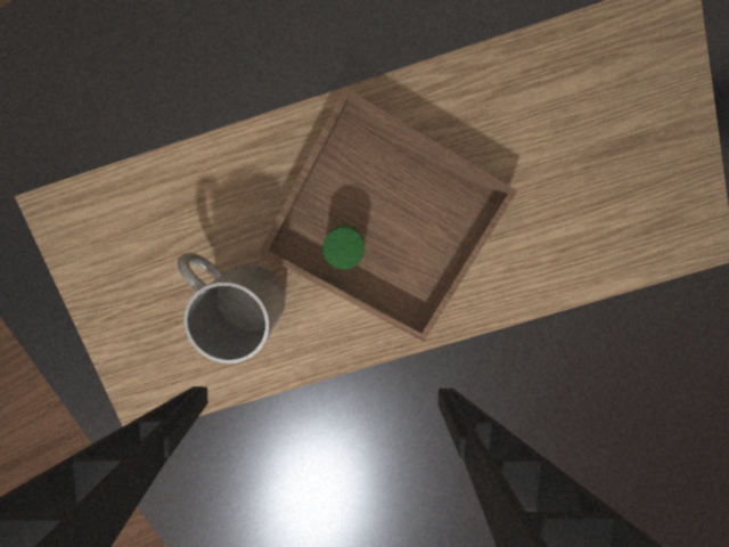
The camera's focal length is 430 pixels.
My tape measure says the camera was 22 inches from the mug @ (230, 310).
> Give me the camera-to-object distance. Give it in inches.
22 inches.
